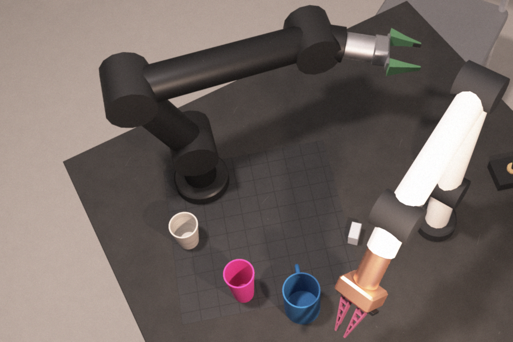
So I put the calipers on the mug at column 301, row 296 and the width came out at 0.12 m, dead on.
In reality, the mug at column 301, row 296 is 0.12 m wide.
